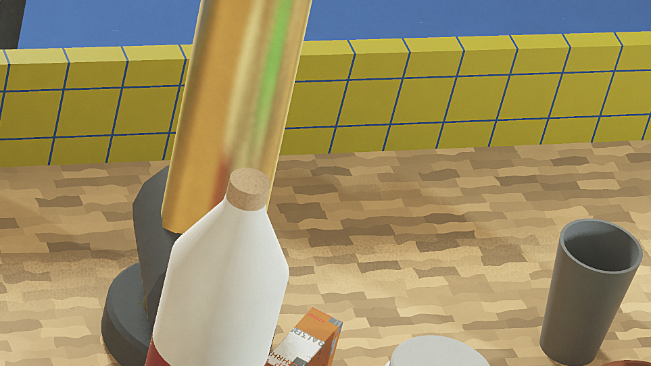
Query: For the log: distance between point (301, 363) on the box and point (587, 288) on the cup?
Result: 0.27 metres
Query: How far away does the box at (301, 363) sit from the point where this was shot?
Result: 2.65 metres
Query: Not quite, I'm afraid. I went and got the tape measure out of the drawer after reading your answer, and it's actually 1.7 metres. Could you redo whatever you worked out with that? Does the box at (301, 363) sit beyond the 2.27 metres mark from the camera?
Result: no
